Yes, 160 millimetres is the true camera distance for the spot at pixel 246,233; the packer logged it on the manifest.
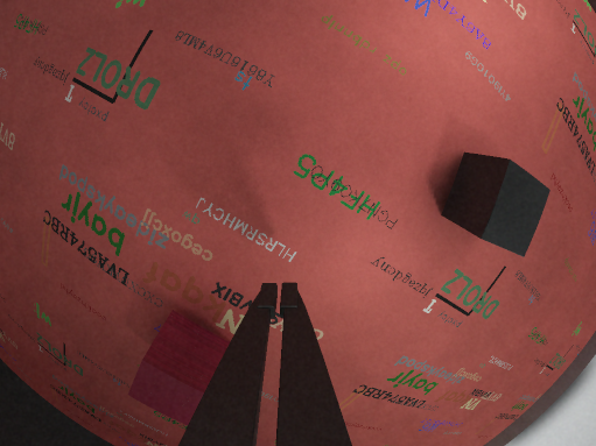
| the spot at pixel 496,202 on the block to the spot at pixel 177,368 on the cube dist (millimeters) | 203 |
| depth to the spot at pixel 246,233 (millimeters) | 160 |
